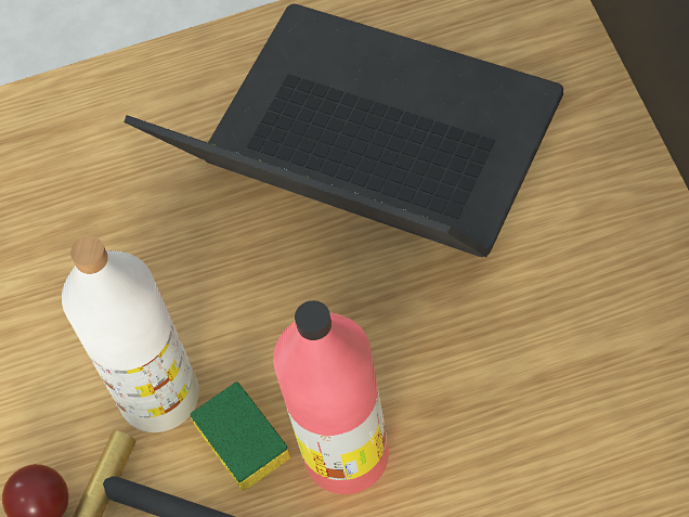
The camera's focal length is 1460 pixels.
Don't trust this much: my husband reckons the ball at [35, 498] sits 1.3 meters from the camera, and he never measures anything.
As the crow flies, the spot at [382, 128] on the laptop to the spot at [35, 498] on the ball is 0.57 meters.
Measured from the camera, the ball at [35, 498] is 1.44 meters away.
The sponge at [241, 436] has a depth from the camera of 1.49 meters.
